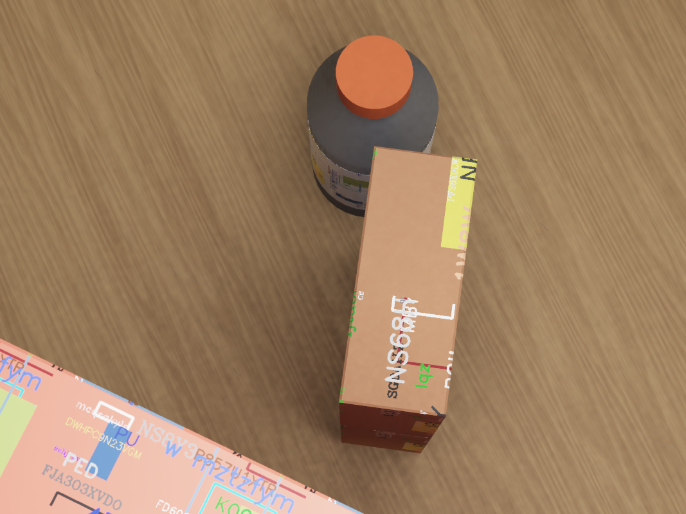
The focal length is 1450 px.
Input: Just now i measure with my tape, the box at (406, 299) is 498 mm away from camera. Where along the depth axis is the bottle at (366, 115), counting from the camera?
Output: roughly 570 mm
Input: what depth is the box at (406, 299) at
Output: 498 mm
